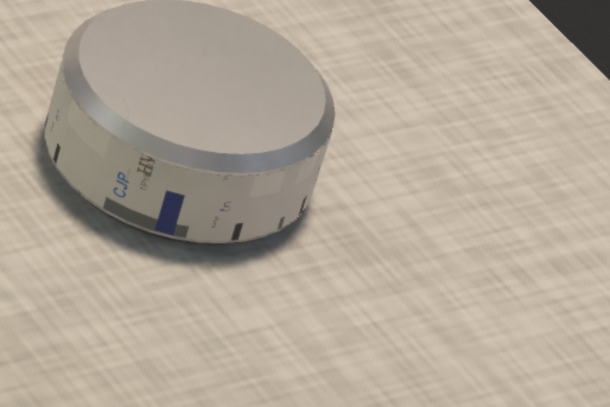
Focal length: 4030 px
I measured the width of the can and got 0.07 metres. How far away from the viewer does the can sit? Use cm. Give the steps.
Actual size = 7.0 cm (from the question)
Endpoints: (54, 85), (323, 159)
Size in pixels = sqrt((323 - 54)^2 + (159 - 85)^2) = 279 px
Distance from the camera = focal length * actual size / size in pixels = 4030 * 7.0 / 279 = 101.1 cm
